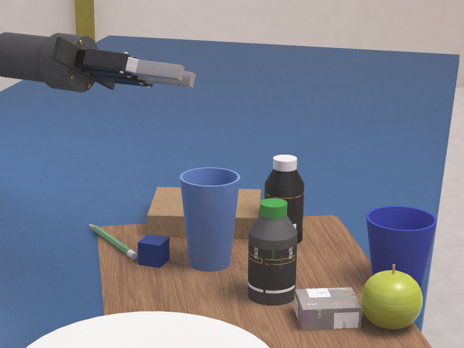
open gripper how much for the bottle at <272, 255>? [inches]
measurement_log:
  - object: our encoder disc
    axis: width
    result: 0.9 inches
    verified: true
2.1 inches
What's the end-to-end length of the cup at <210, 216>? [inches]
It comes to about 5 inches.
